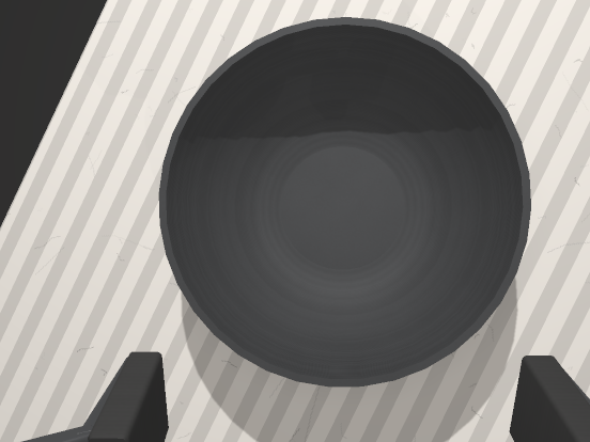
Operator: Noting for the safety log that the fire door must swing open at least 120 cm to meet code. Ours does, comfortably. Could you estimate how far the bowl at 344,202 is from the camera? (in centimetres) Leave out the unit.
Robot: 26
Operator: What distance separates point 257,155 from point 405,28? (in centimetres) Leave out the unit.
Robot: 9
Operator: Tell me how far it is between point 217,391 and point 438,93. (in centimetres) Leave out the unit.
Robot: 17
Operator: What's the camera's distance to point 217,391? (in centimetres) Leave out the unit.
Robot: 27
